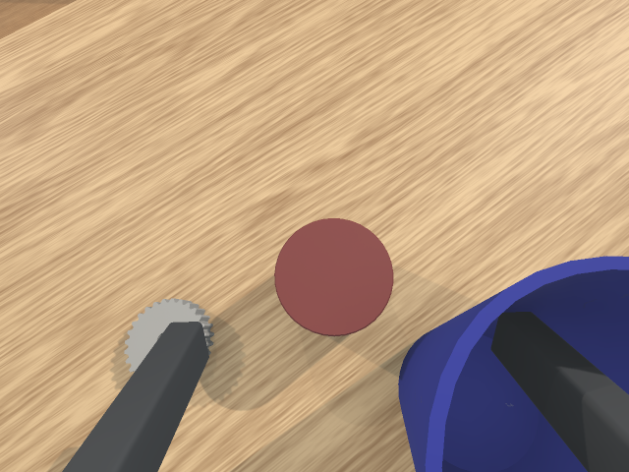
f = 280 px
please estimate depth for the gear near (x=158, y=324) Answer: About 14.3 centimetres.
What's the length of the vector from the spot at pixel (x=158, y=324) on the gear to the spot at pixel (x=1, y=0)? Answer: That's roughly 255.1 centimetres.
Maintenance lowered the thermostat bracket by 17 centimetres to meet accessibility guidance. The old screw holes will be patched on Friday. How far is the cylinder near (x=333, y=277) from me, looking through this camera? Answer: Approximately 11.6 centimetres.
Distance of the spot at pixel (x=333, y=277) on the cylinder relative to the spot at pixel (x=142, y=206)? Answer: They're about 13.7 centimetres apart.
